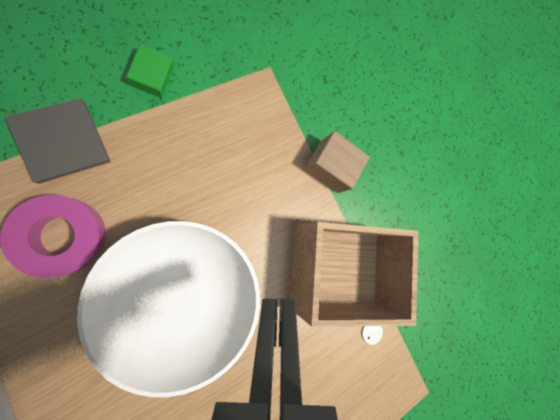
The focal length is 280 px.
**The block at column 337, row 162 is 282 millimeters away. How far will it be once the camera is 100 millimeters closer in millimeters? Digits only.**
182

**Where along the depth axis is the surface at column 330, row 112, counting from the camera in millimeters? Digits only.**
323

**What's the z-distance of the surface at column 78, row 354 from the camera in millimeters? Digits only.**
238

